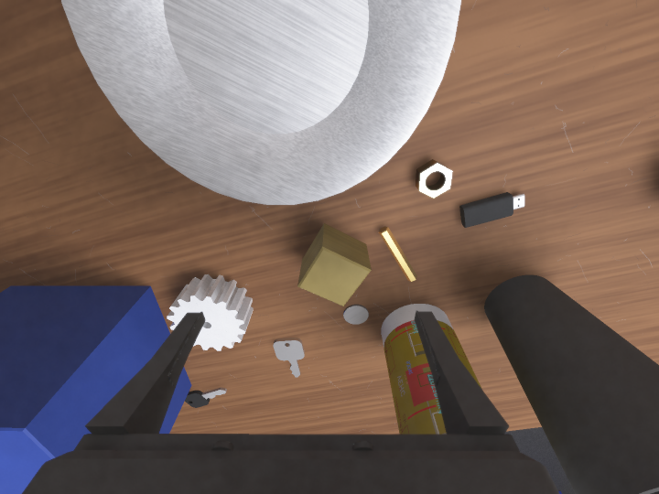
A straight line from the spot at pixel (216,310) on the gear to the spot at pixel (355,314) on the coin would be 9.3 centimeters long.
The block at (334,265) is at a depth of 15 centimeters.
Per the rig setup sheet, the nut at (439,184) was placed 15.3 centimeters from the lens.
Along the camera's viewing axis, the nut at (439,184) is 15.3 centimeters out.
